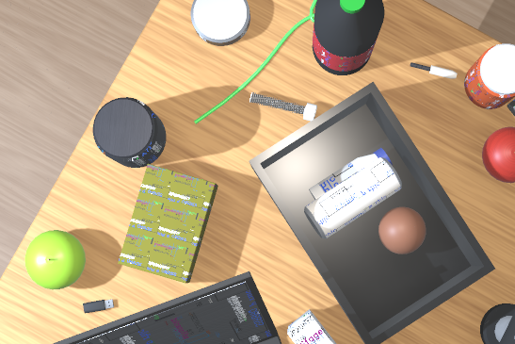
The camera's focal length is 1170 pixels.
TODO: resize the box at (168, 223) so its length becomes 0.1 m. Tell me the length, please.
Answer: Approximately 0.14 m
